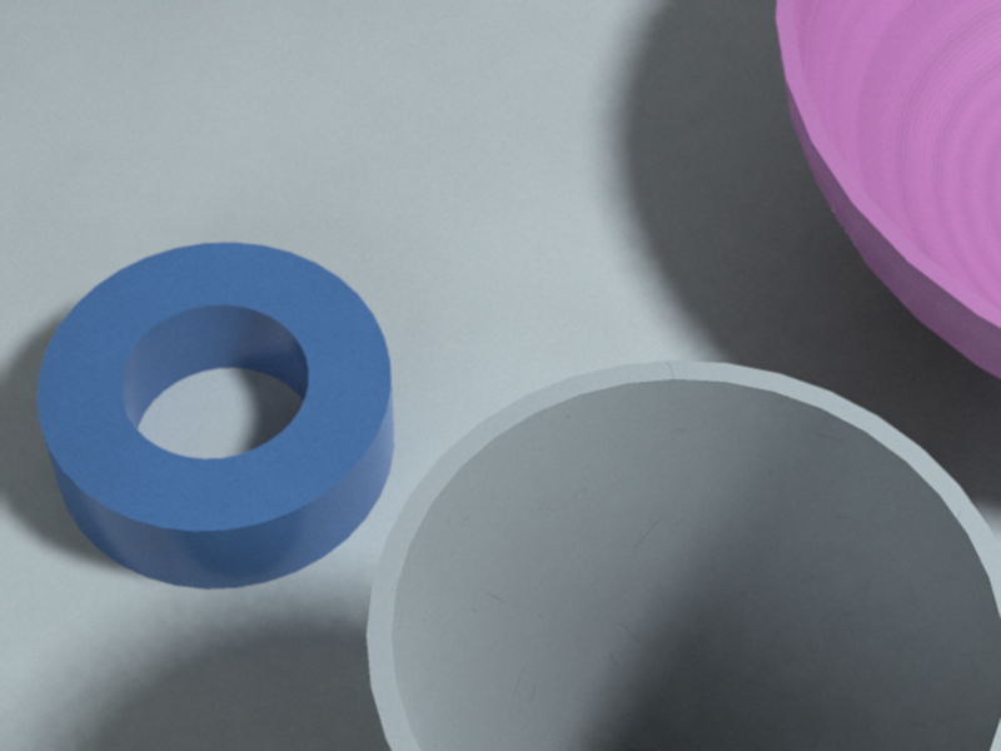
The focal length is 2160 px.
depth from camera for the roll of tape 0.382 m
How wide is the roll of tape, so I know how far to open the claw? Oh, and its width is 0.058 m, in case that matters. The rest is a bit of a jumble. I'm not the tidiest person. 0.058 m
